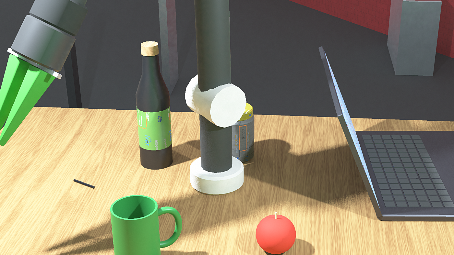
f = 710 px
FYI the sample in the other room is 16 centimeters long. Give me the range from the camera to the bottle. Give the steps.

Real size: about 23.6 cm
Edges: (149, 41), (156, 169)
Apparent size = sqrt((156 - 149)^2 + (169 - 41)^2) = 128 px
Distance = focal length * real size / apparent size = 710 * 23.6 / 128 = 130.9 cm
